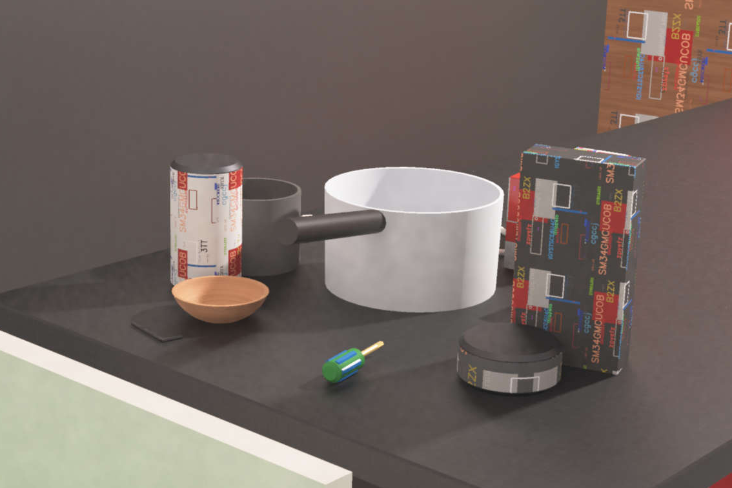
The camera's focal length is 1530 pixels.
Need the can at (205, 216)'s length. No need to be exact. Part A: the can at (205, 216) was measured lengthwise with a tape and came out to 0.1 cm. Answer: About 0.1 m, going by the photo. Is 0.1 cm a typo?
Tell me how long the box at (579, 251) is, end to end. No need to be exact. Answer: 0.2 m.
